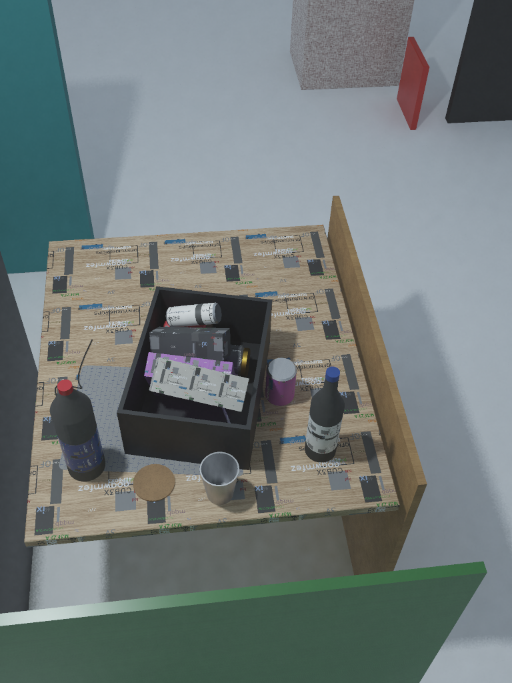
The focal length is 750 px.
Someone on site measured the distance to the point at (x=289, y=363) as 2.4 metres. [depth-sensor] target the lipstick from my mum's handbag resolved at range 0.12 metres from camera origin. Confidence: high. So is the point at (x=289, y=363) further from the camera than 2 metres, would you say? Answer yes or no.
yes
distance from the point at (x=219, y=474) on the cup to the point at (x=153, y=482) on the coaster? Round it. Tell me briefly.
0.2 metres
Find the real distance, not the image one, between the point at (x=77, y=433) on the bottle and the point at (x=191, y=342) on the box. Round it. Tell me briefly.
0.5 metres
